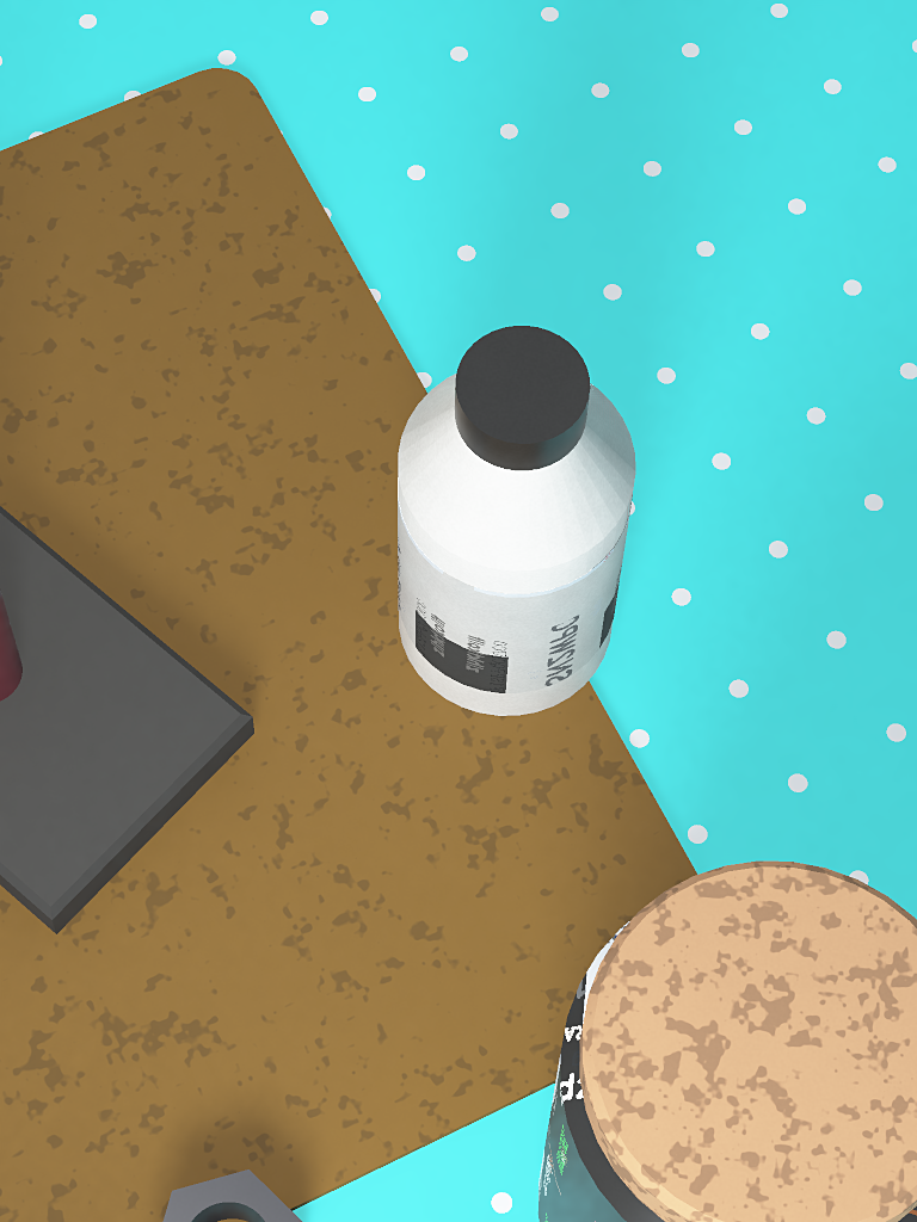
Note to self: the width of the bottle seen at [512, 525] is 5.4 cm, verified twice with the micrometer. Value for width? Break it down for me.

True size ≈ 5.4 cm, as given
There's nothing to calculate: the width is 5.4 cm.
